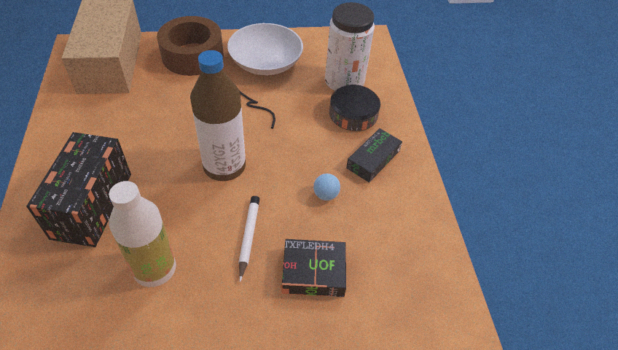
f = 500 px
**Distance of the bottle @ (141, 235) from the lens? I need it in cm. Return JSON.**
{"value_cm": 55.4}

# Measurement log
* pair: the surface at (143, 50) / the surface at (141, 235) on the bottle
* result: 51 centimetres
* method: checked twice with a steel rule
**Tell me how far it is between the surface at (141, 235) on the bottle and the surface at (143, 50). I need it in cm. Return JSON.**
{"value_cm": 51}

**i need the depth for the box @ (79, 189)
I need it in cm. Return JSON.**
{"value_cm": 63.6}

